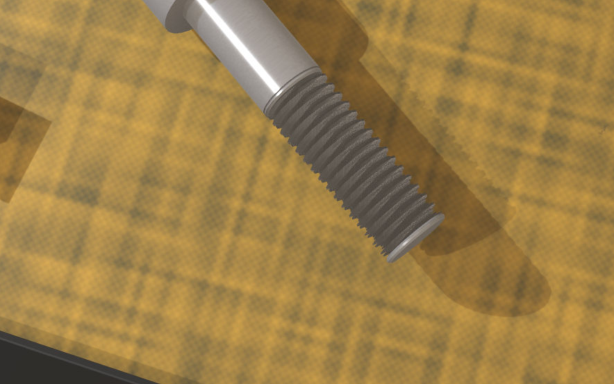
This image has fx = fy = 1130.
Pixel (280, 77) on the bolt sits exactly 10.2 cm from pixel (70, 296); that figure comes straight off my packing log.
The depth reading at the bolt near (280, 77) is 35.9 cm.
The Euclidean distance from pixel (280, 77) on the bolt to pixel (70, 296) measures 10.2 cm.
